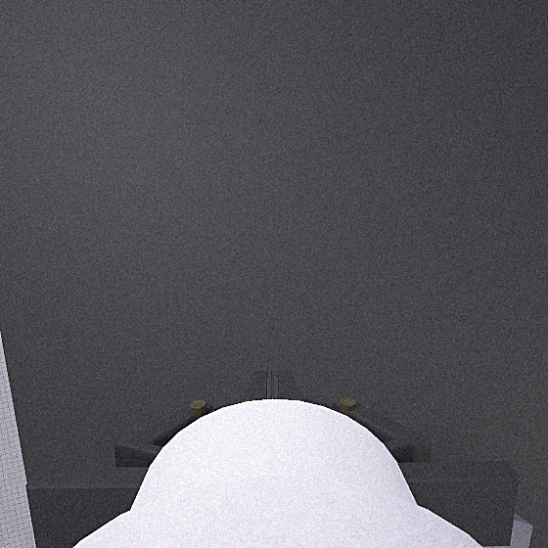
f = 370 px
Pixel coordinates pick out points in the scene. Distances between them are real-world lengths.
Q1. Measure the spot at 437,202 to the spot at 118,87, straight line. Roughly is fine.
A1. 20 cm.

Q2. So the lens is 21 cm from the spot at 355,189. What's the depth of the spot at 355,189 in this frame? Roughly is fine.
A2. 21 cm.

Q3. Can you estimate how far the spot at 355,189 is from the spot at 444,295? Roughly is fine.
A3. 8 cm.

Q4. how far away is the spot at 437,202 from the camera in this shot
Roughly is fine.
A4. 22 cm.

